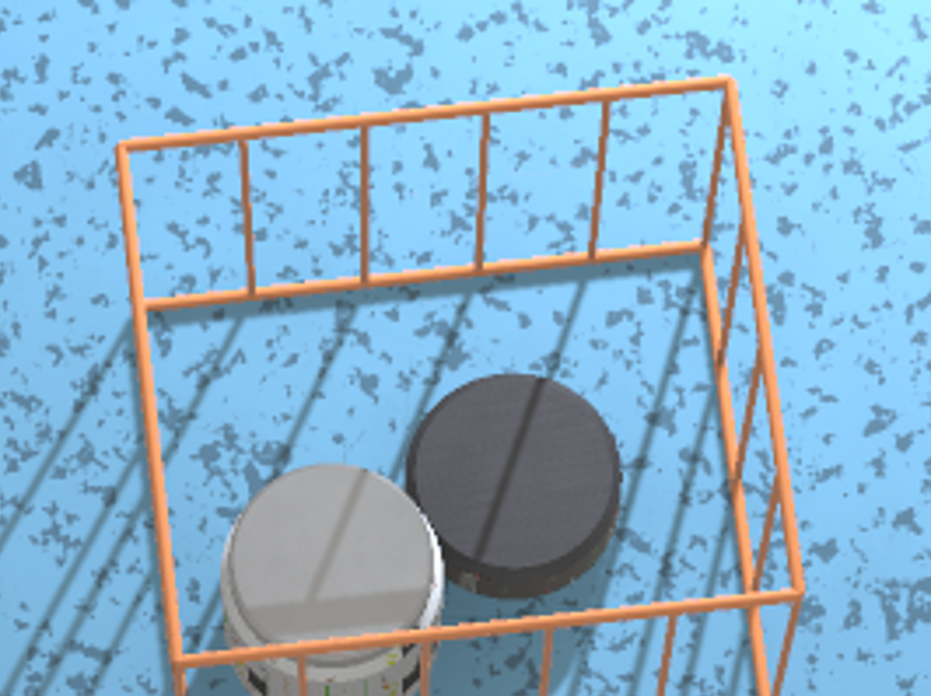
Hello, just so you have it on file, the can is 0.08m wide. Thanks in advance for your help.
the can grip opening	0.08m
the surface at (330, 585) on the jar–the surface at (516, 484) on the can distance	0.11m
